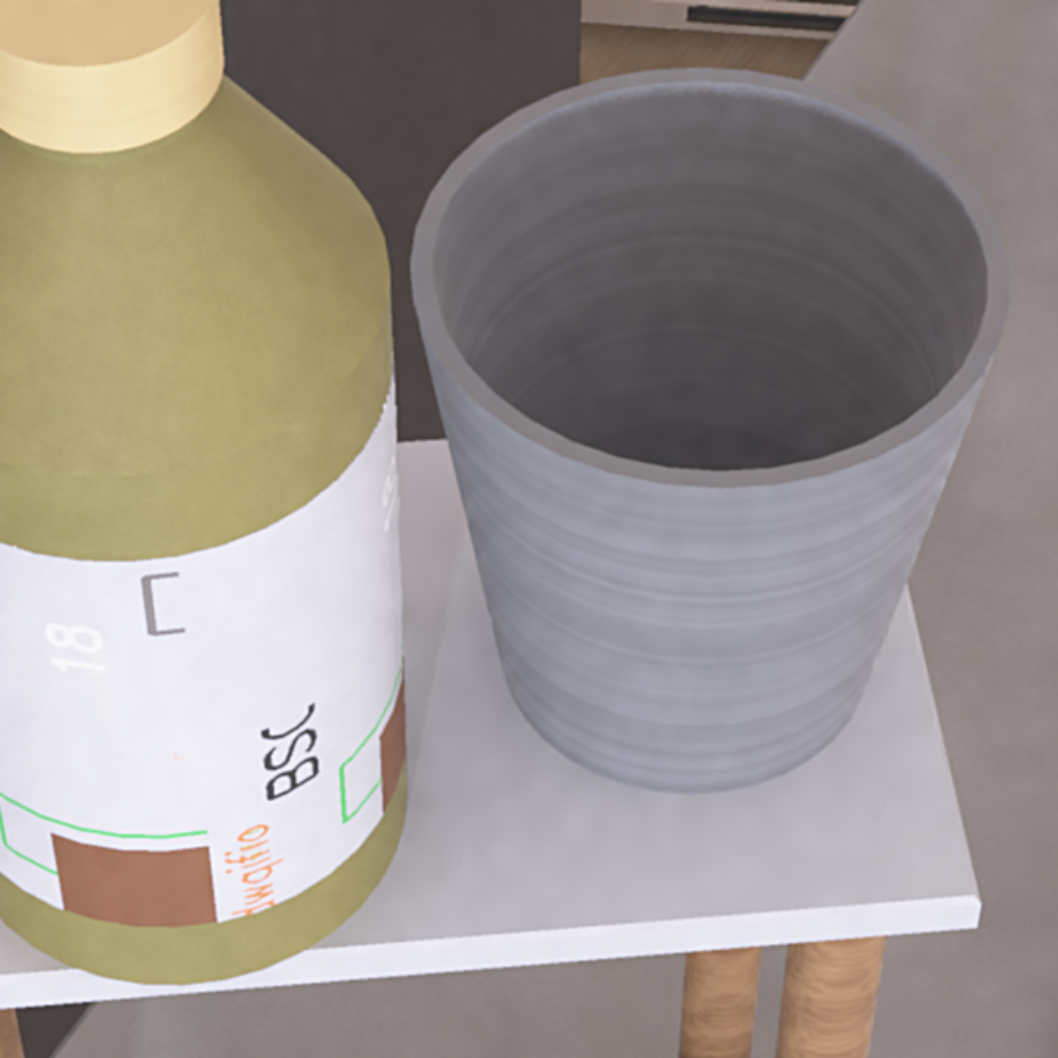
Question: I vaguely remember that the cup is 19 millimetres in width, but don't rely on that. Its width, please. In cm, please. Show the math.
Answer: Distance from the camera ≈ 46.6 cm
Edge pixels: (458, 485), (993, 356)
Apparent span = √((993 − 458)² + (485 − 356)²) = 550 px
Focal length ≈ 3360 px
Actual span = distance from the camera × apparent span / focal length = 46.6 × 550 / 3360 = 7.6 cm
